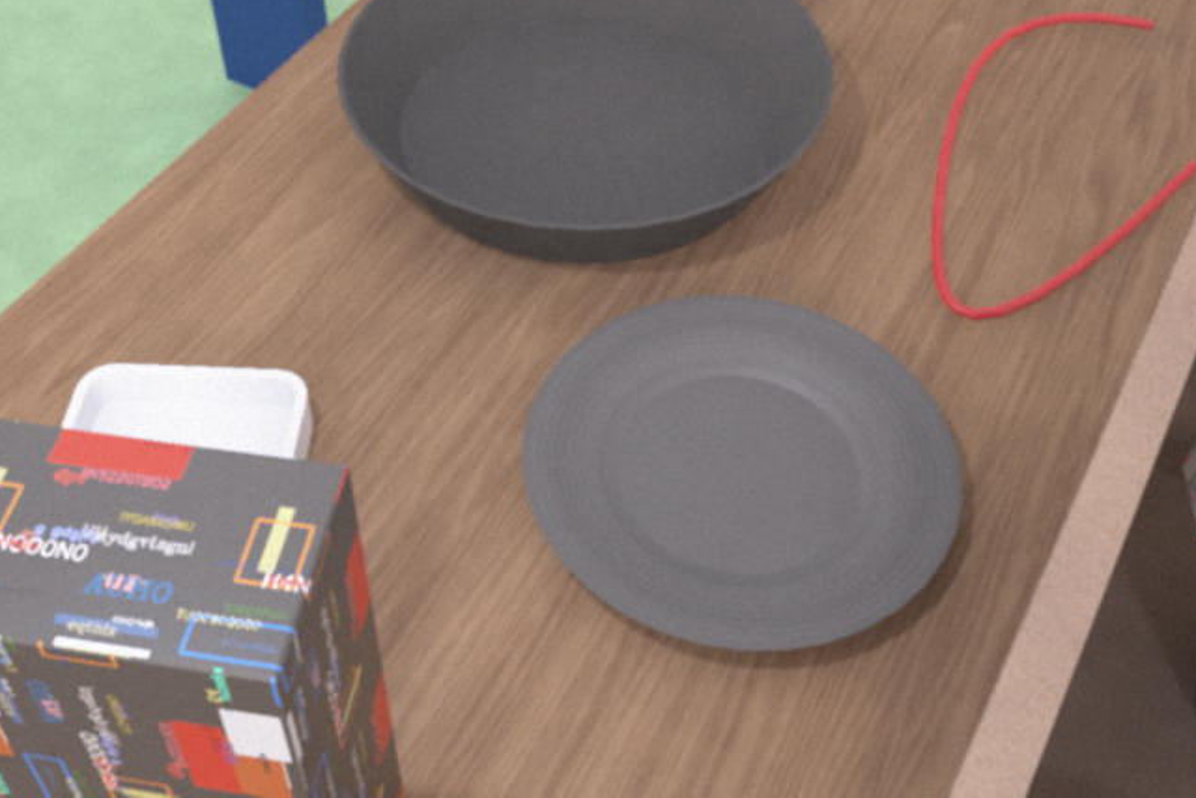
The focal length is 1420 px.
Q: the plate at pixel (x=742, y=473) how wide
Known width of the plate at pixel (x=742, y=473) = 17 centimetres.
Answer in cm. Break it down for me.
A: Actual size: about 17.0 cm (from the question)
So the width is 17.0 cm.
